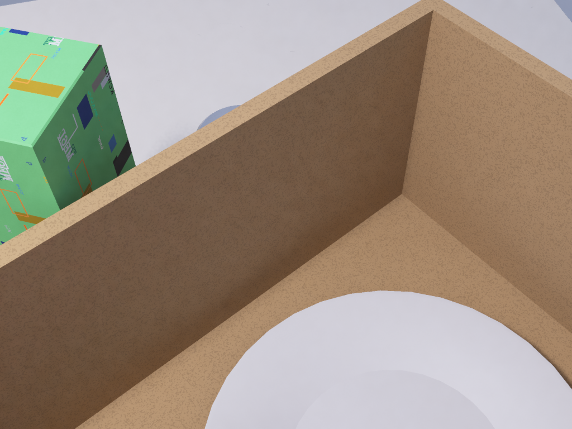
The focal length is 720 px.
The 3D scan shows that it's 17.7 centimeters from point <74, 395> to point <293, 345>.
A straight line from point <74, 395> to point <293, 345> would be 17.7 centimeters long.
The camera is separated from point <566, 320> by 61.7 centimeters.
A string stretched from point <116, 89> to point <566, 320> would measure 53.8 centimeters.
